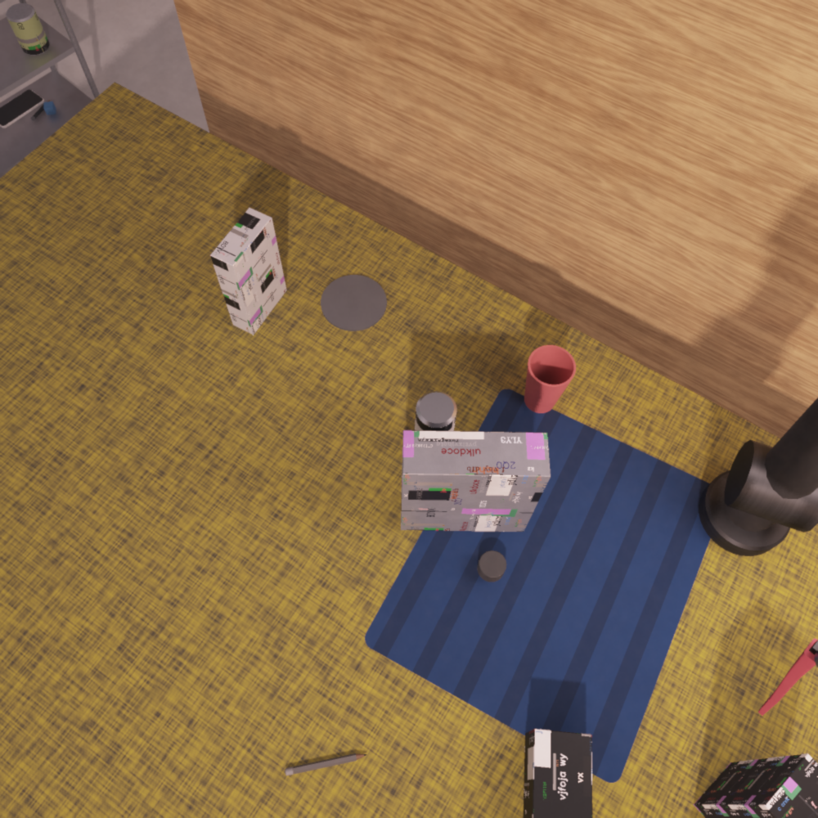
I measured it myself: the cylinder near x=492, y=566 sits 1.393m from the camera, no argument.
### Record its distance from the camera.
1.393m

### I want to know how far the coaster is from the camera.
1.674m

